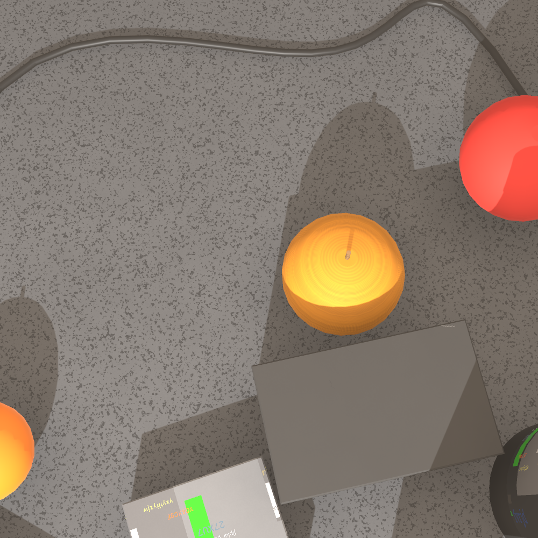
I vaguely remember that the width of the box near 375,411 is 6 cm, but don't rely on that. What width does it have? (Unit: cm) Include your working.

Depth ≈ 43.7 cm
Edge pixels: (362, 342), (392, 479)
Size in the image = √((392 - 362)² + (479 - 342)²) = 140 px
Focal length ≈ 820 px
Real size = depth · size in the image / focal length = 43.7 · 140 / 820 = 7.5 cm
